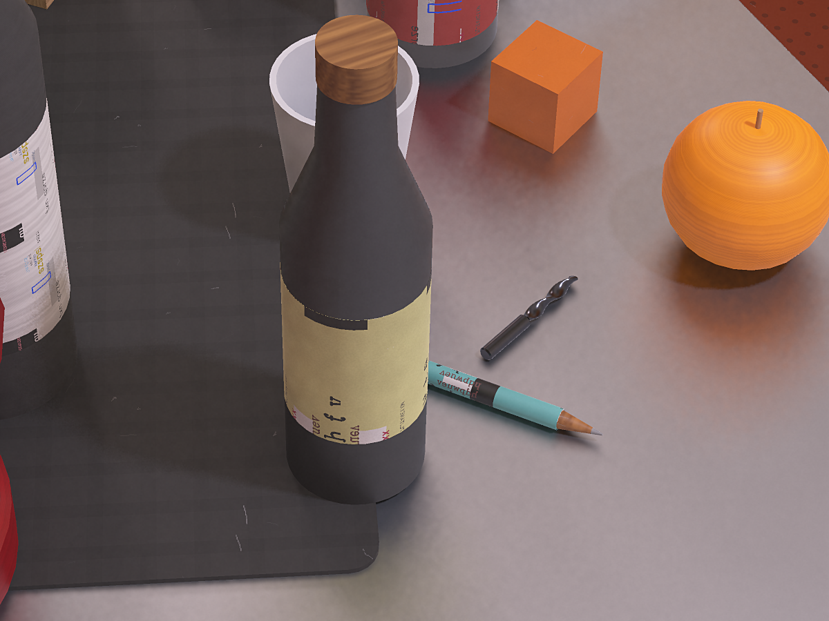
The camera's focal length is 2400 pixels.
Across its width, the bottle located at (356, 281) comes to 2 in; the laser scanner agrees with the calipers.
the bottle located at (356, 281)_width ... 2 in
